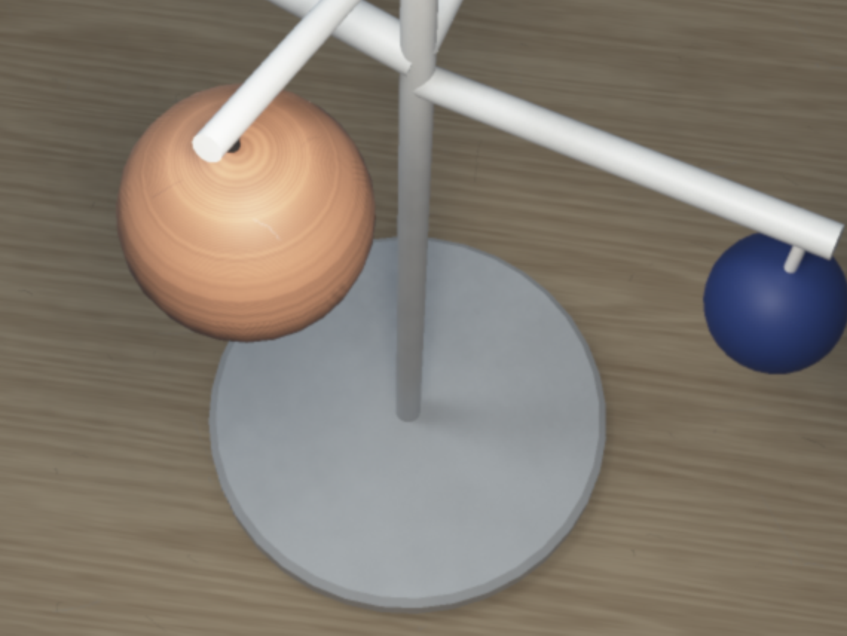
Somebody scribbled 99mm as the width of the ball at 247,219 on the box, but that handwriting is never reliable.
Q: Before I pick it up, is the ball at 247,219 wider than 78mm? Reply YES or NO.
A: NO
